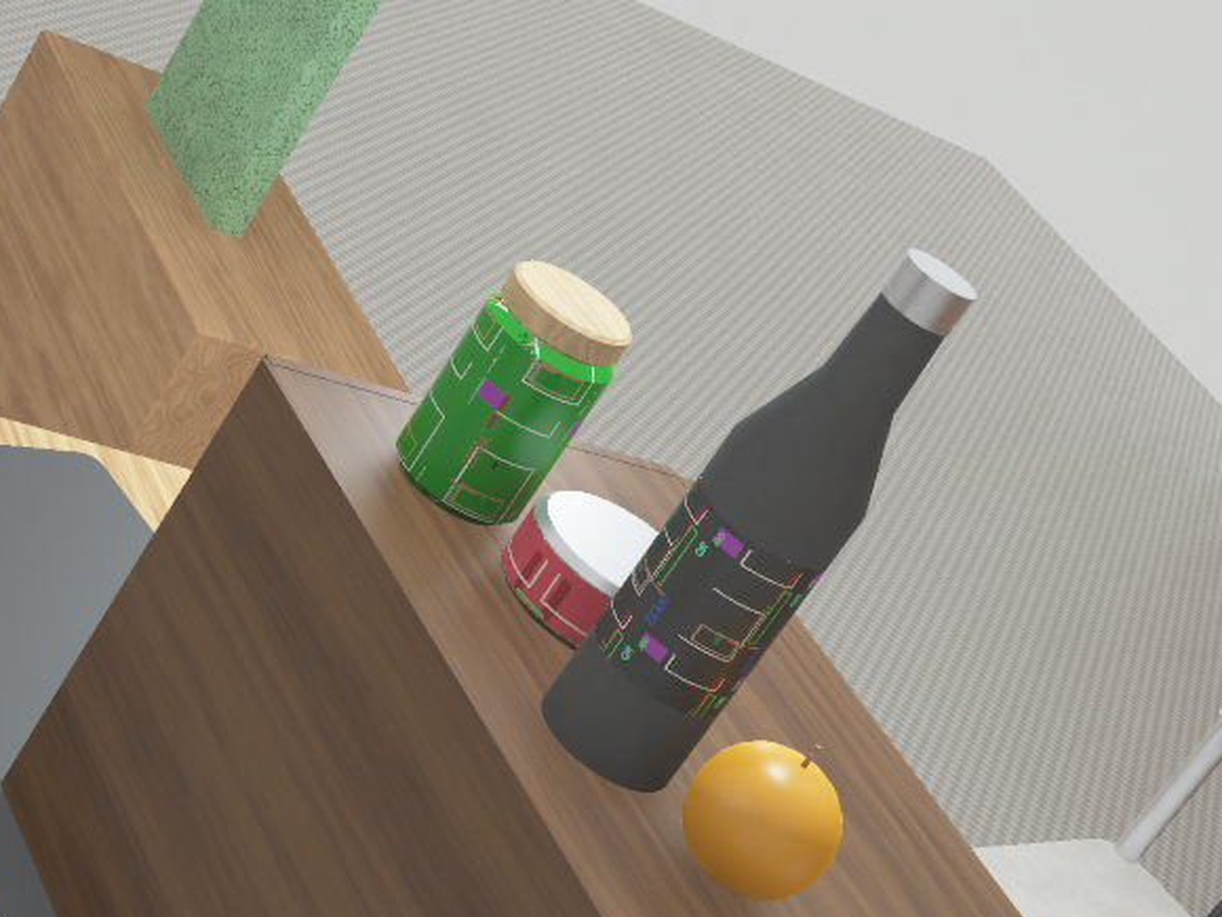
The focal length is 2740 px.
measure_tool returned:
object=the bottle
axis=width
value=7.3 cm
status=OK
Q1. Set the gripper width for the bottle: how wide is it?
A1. Using the given value, 7.3 cm.

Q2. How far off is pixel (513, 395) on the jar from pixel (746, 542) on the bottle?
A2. I get 21.2 cm.

